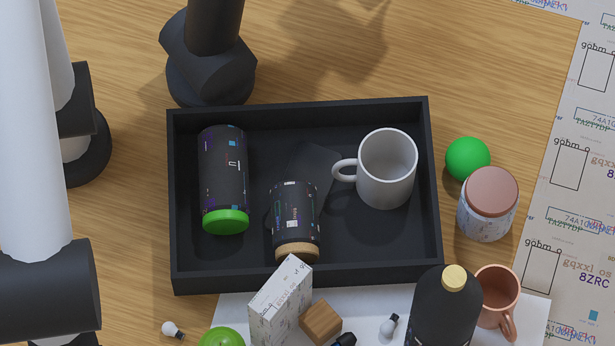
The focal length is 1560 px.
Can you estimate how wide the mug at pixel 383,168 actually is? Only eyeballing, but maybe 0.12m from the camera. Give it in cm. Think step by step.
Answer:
Depth: about 223.0 cm
Edges: (359, 146), (412, 189)
Span in pixels = sqrt((412 - 359)^2 + (189 - 146)^2) = 68 px
Physical span = depth * span in pixels / focal length = 223.0 * 68 / 1560 = 9.7 cm
